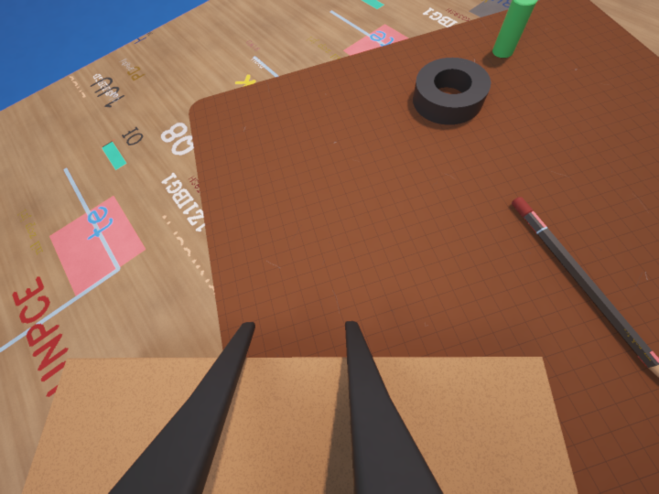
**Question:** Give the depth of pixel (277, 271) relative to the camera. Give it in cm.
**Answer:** Close to 23.2 cm.

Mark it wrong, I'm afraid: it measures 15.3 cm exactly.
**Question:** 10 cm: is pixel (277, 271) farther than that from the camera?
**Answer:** Yes.

